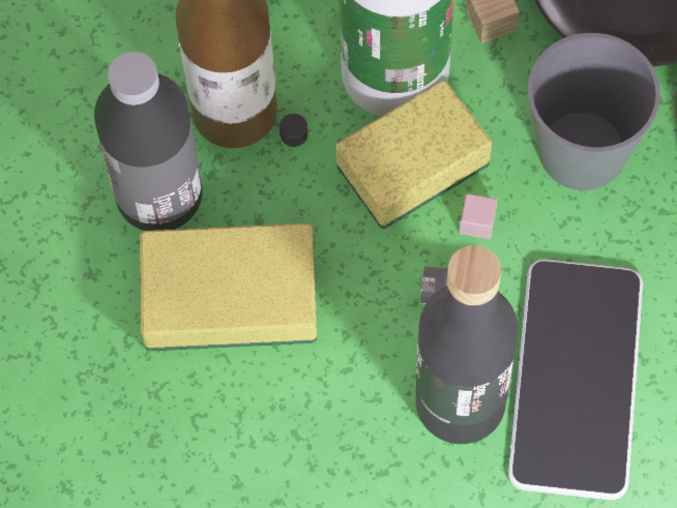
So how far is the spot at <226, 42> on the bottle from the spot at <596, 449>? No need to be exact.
0.4 meters
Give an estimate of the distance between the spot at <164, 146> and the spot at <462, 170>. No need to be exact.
0.2 meters
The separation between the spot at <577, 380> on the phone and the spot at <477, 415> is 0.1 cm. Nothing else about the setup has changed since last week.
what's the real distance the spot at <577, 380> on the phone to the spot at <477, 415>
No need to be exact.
About 0.1 meters, going by the photo. Is 0.1 cm a typo?
